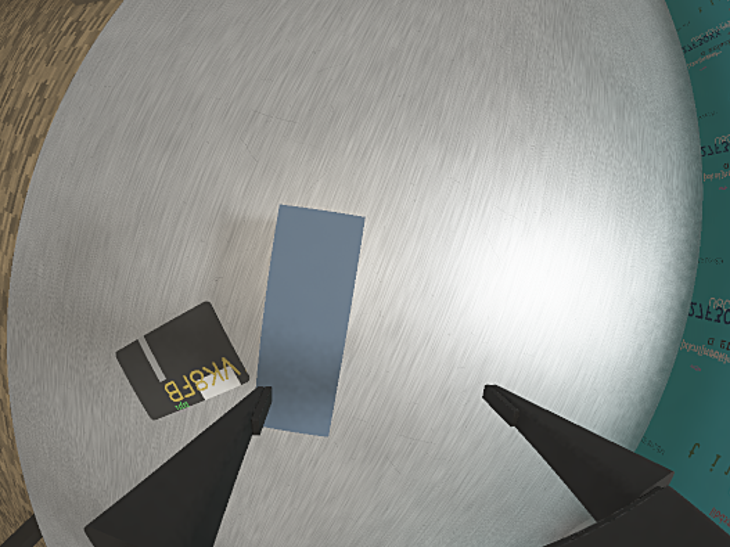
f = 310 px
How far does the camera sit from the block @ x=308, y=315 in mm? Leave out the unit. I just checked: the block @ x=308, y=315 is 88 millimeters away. 88
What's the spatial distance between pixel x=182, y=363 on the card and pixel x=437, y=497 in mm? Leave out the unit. 153
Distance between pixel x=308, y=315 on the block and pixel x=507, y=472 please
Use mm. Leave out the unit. 156
